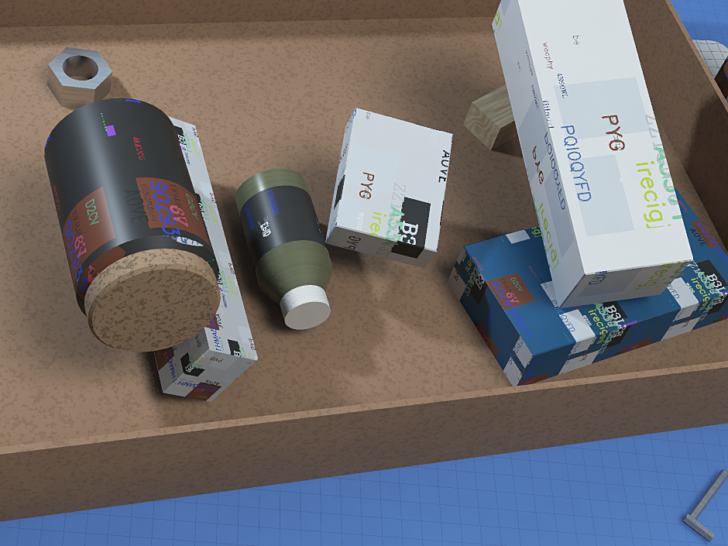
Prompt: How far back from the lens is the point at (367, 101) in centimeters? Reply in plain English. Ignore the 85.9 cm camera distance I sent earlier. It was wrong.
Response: The depth of the point at (367, 101) is 105.2 centimetres.

